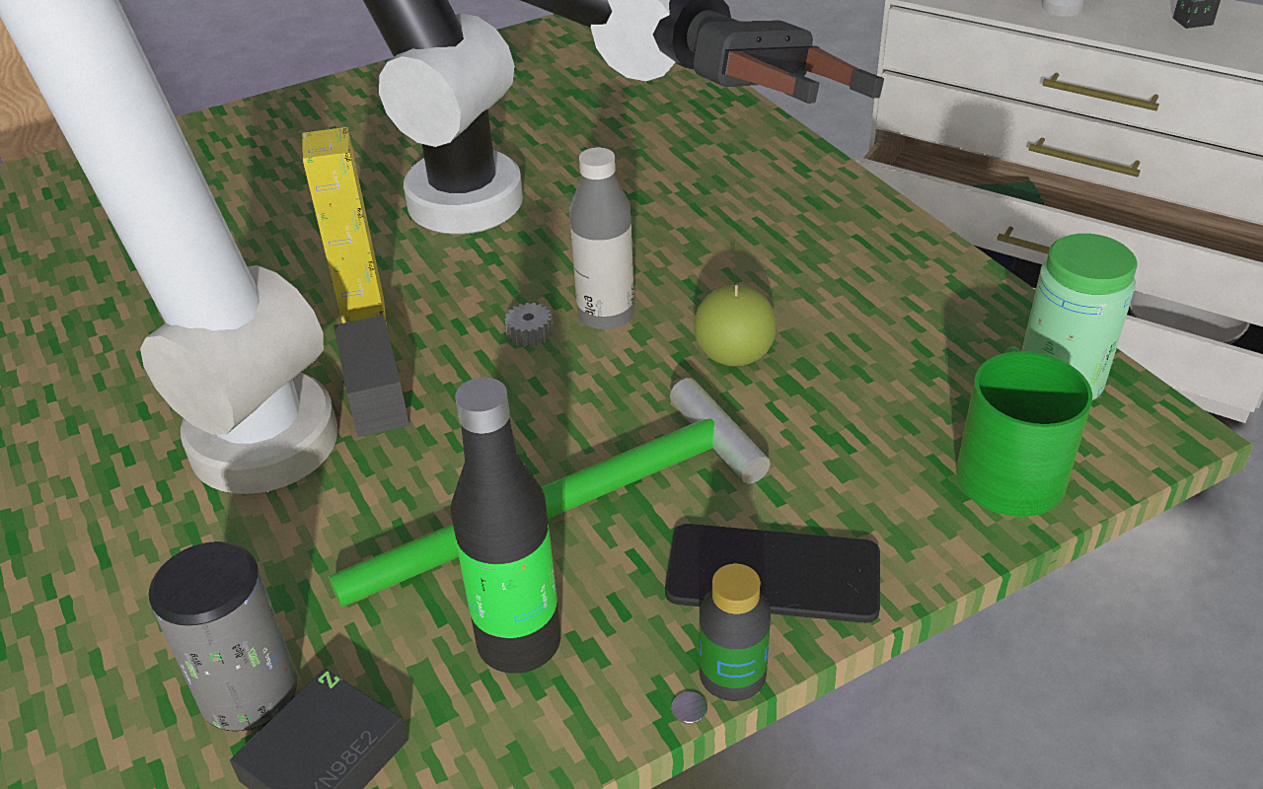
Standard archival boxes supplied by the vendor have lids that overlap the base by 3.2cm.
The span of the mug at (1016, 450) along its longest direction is 12.5cm.
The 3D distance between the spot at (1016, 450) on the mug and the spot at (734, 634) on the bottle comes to 26.9cm.
